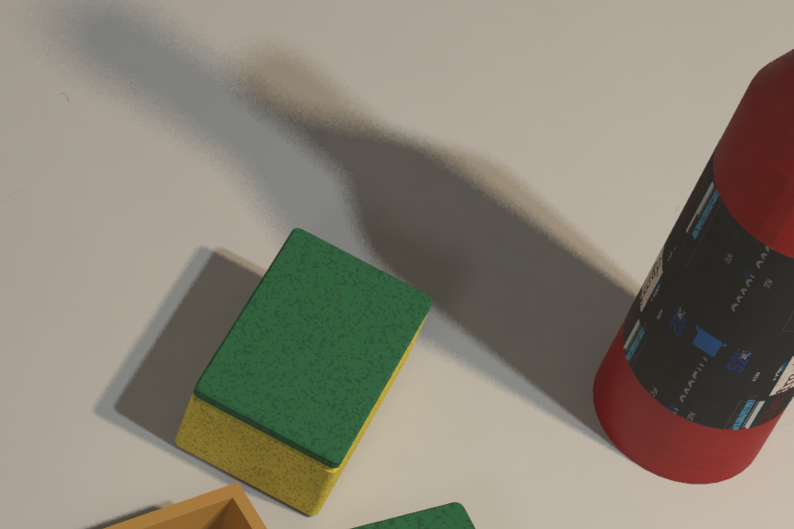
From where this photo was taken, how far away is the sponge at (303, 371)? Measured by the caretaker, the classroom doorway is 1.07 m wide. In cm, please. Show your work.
Physical span: about 6.7 cm
Endpoints: (230, 328), (376, 412)
Span in pixels = sqrt((376 - 230)^2 + (412 - 328)^2) = 168 px
Focal length: about 3380 px
Distance from the camera = focal length * physical span / span in pixels = 3380 * 6.7 / 168 = 134.8 cm
